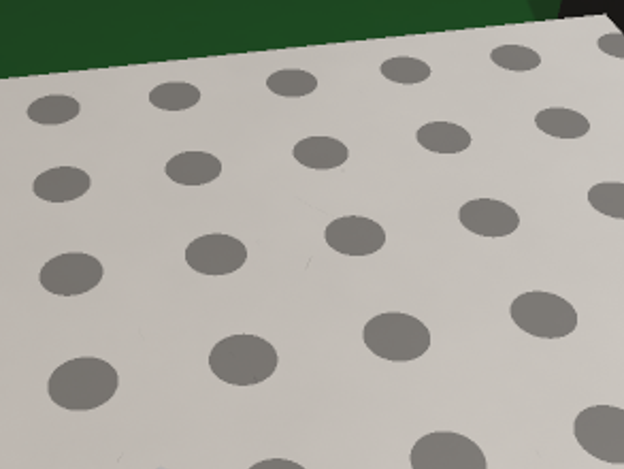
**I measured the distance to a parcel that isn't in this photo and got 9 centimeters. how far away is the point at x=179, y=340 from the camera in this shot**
31.7 centimeters

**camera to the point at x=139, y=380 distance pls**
30.4 centimeters

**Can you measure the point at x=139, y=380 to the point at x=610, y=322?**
14.7 centimeters

